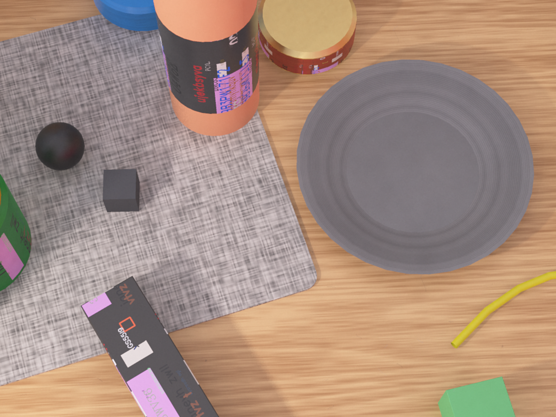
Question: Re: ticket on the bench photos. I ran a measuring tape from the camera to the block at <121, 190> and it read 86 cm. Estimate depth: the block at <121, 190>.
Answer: It's 86 cm, as stated.

